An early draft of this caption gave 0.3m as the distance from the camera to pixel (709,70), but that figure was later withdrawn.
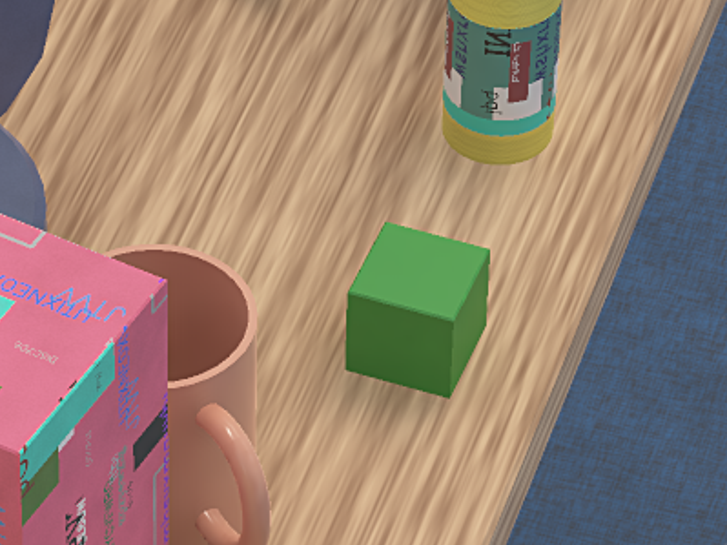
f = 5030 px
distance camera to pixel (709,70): 3.2m
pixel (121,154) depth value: 1.9m
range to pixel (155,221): 1.9m
